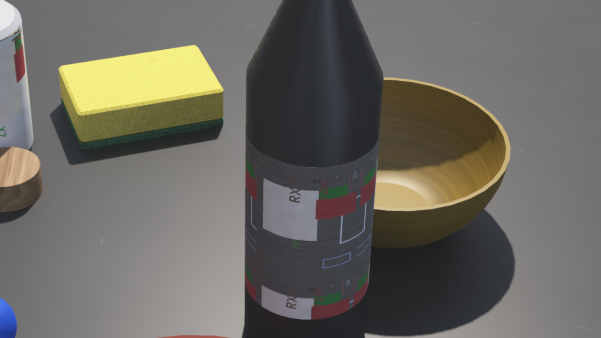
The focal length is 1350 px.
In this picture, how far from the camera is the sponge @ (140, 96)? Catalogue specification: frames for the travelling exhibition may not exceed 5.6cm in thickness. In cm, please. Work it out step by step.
True span ≈ 12.0 cm
Edges: (64, 109), (220, 84)
Apparent span = √((220 − 64)² + (109 − 84)²) = 158 px
Depth = focal length × true span / apparent span = 1350 × 12.0 / 158 = 102.5 cm
